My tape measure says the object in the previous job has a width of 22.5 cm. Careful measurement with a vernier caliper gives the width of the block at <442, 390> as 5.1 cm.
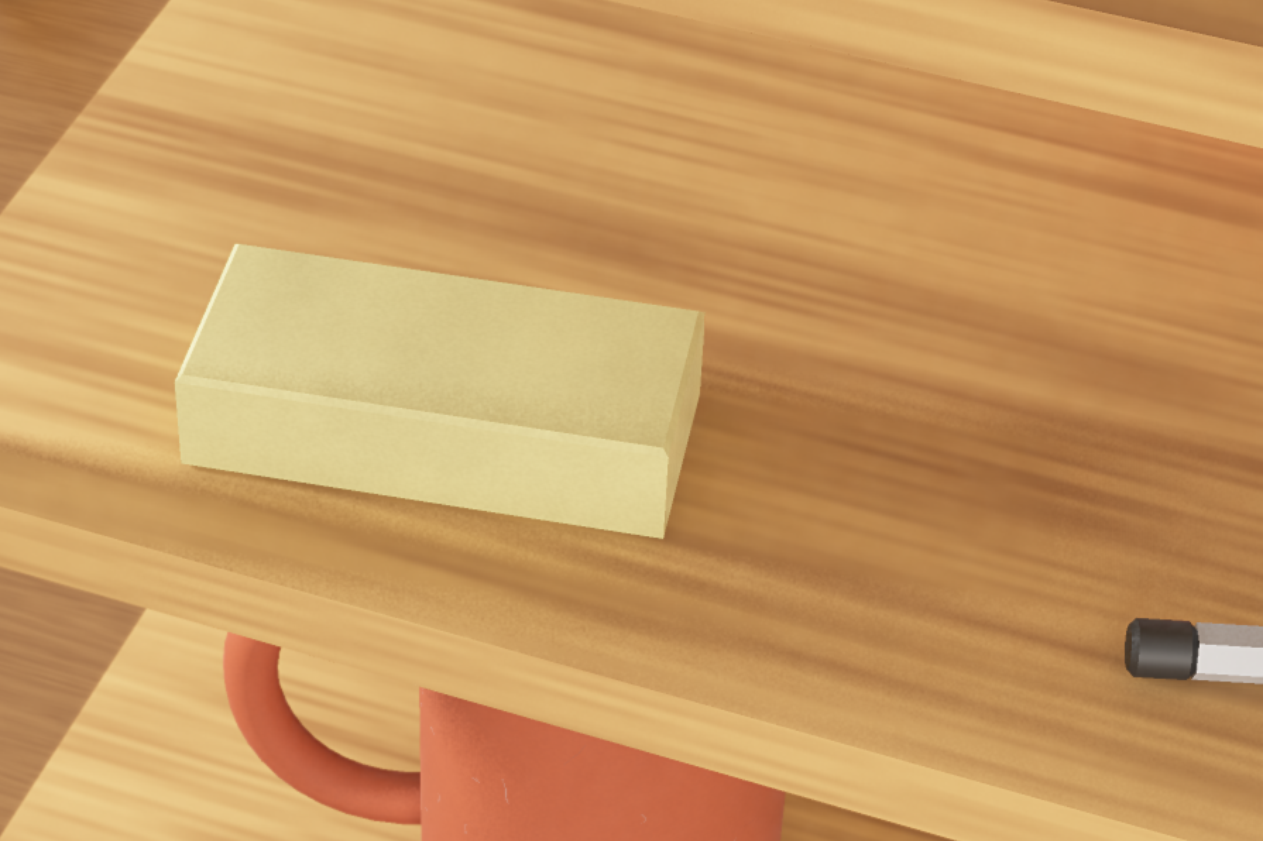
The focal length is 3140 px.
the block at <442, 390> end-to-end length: 10.7 cm
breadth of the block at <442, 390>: 5.1 cm
